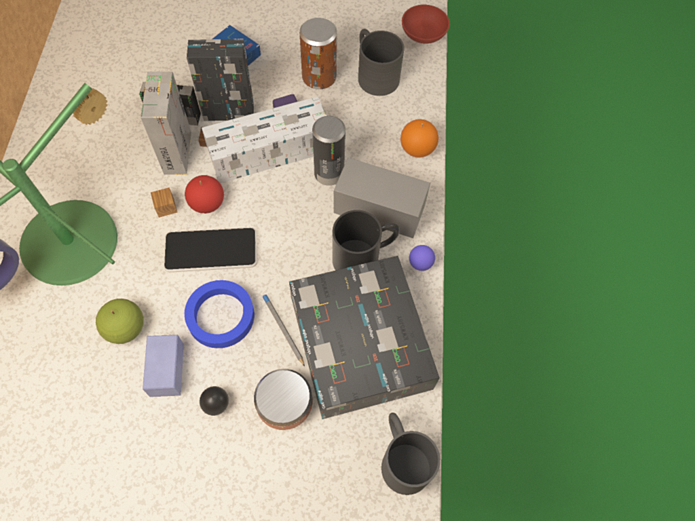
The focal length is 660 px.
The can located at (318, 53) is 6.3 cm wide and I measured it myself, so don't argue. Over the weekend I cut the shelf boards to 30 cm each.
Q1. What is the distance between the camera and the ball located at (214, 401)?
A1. Around 95 cm

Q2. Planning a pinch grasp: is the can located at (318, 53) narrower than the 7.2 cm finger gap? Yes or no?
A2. Yes

